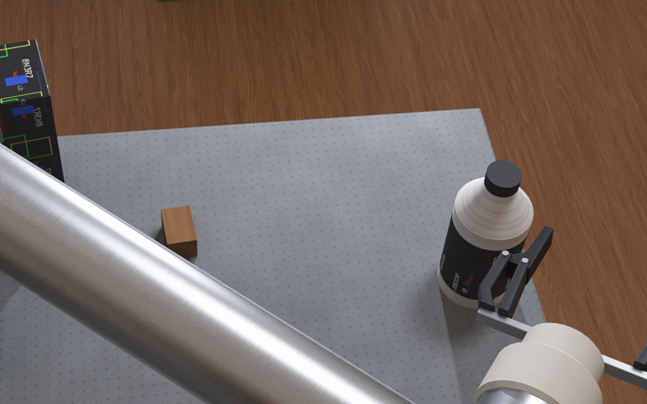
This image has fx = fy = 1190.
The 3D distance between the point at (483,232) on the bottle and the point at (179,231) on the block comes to 0.281 m.
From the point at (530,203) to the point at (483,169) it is 0.171 m.
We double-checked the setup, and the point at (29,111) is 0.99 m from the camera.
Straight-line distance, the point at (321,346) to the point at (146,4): 2.018 m.
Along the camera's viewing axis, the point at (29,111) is 0.99 m out.
